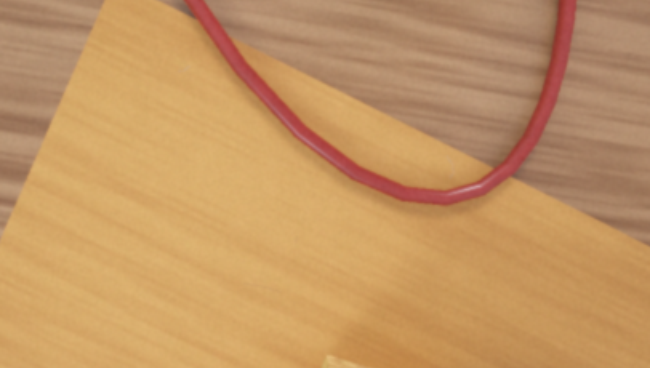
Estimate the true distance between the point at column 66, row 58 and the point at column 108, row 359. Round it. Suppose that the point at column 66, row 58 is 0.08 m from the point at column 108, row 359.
0.08 m
